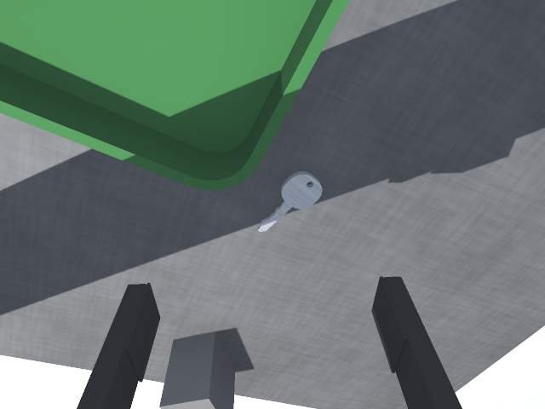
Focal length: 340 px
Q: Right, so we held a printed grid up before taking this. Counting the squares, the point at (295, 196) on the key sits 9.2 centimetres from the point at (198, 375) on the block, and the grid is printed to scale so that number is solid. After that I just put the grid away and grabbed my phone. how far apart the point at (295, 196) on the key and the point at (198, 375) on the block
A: 9.2 centimetres.
